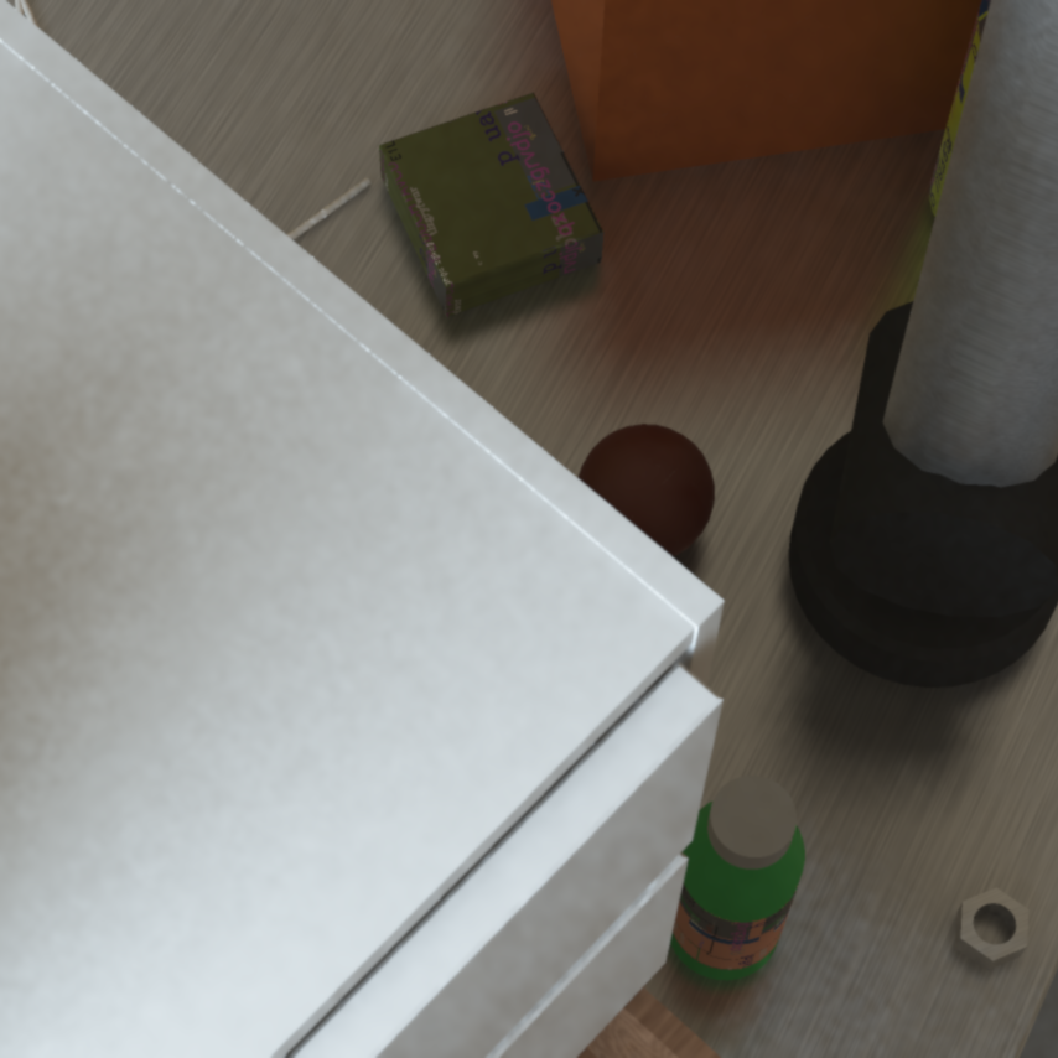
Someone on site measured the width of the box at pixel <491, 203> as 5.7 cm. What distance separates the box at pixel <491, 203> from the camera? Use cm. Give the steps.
Actual size = 5.7 cm (from the question)
Opposite edges: (408, 232), (573, 173)
Size in the image = sqrt((573 - 408)^2 + (232 - 173)^2) = 175 px
Focal length ≈ 2630 px
Depth = focal length * actual size / size in the image = 2630 * 5.7 / 175 = 85.7 cm
